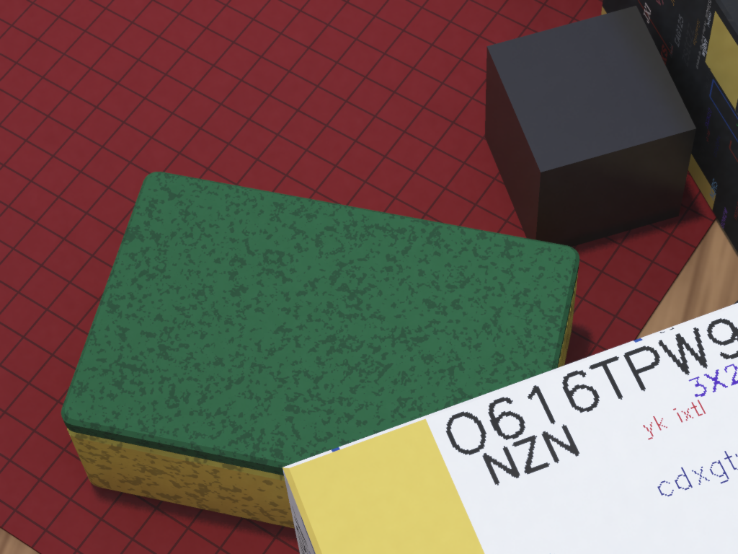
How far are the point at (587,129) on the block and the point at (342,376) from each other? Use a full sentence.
A straight line from the point at (587,129) on the block to the point at (342,376) would be 8.8 centimetres long.
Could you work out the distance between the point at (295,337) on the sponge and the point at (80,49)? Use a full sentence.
Measured in 3D, the distance from the point at (295,337) on the sponge to the point at (80,49) is 13.7 centimetres.
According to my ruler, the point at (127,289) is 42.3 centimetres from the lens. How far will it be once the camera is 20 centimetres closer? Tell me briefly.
It works out to 22.3 centimetres.
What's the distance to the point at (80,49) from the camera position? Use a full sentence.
The camera sees the point at (80,49) at a depth of 50.7 centimetres.
